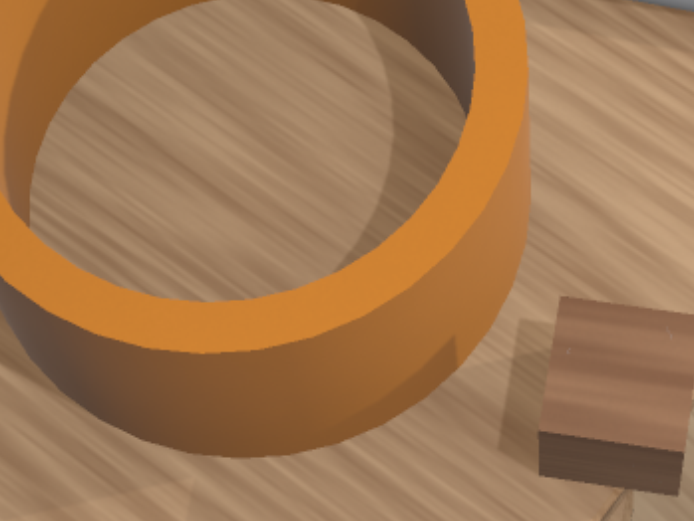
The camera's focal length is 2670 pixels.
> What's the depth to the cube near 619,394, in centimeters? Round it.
40 cm
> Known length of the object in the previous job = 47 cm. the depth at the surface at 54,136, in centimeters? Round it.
45 cm
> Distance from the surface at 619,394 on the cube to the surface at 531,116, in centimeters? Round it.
6 cm
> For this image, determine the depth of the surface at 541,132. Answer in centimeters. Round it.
45 cm
